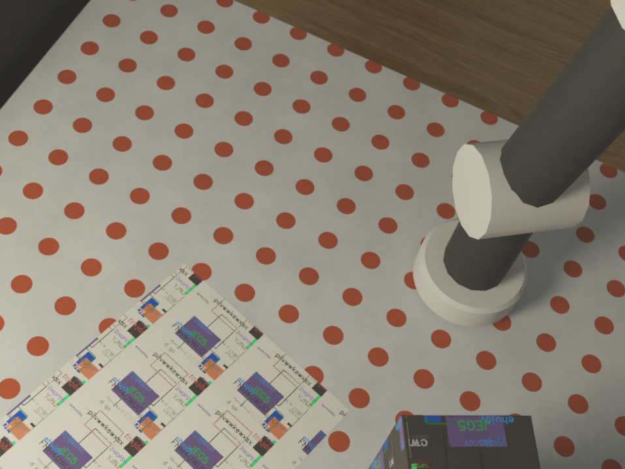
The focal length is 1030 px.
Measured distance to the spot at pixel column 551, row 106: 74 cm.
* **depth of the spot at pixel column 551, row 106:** 74 cm
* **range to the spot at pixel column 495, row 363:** 97 cm
